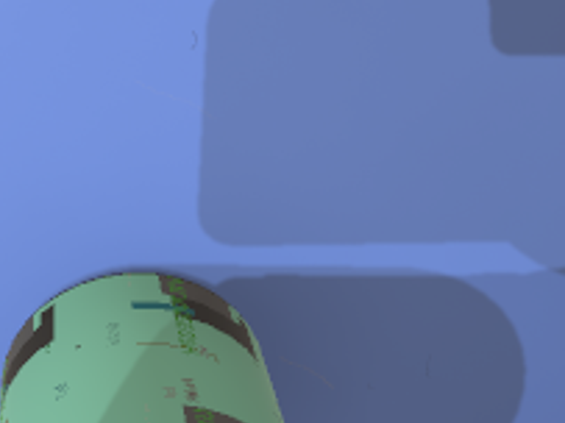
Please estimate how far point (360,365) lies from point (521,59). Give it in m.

Just about 0.084m.

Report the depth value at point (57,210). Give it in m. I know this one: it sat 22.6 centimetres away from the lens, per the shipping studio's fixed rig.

Based on your figure, 0.226m.

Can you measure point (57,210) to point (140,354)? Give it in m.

Straight line: 0.044m.

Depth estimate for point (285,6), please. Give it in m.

0.217m.

